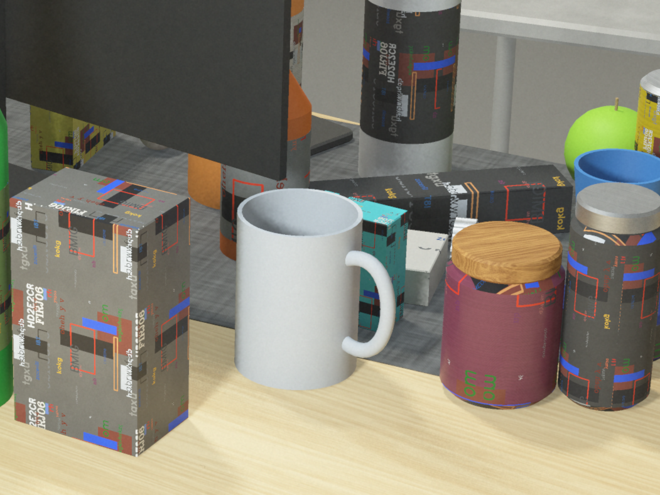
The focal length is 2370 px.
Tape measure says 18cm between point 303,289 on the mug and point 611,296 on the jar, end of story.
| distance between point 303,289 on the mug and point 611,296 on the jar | 18cm. |
